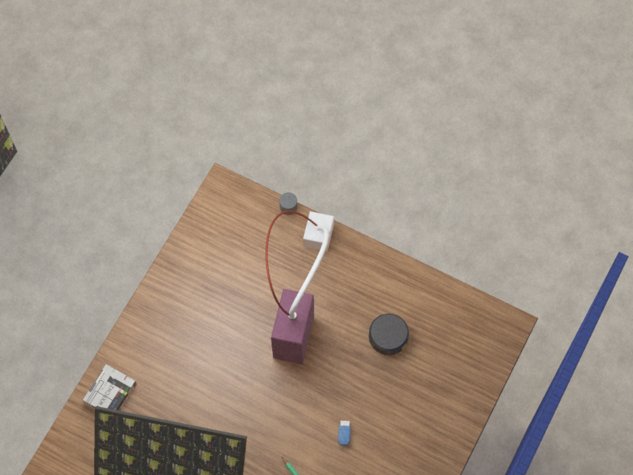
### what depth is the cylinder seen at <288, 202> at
9.9 ft

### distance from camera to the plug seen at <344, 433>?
9.3 ft

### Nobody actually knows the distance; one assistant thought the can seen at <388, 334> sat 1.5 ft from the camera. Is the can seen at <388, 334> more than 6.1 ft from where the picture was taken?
yes

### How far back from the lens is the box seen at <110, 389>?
9.4 ft

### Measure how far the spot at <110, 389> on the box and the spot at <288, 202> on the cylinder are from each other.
1.9 ft

